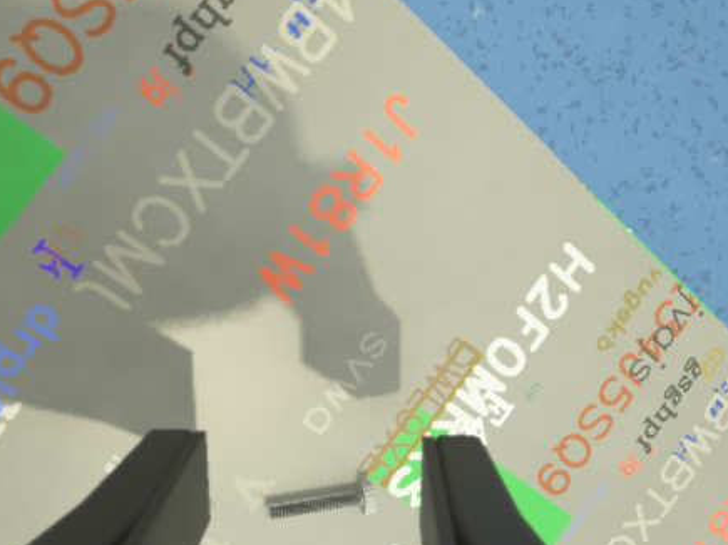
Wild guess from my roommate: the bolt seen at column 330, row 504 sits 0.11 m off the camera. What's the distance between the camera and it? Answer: 0.139 m.
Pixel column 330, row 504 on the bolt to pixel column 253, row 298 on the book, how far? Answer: 0.049 m.
